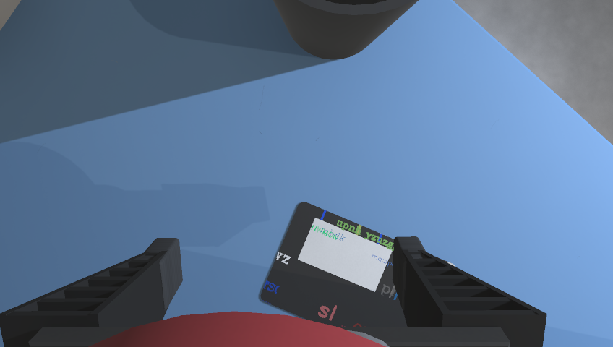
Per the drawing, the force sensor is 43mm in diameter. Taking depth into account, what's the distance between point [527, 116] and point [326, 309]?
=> 140mm
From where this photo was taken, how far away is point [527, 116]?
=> 236mm
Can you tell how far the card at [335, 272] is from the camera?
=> 234mm
